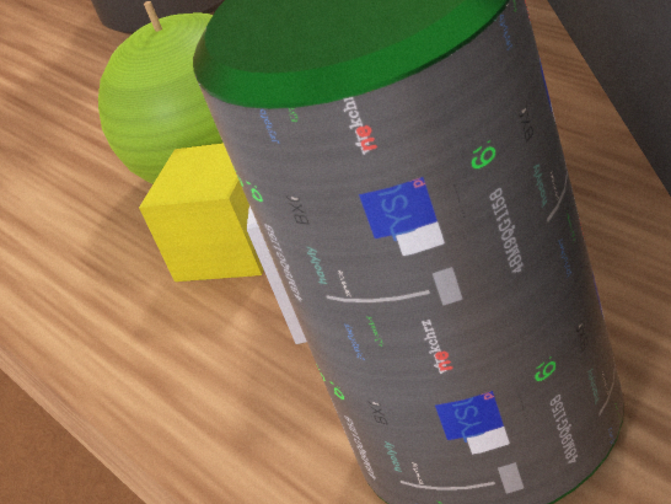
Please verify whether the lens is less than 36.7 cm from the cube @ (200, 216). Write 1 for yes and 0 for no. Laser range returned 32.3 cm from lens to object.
1
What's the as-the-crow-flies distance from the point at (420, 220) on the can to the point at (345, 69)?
It comes to 2.7 cm.
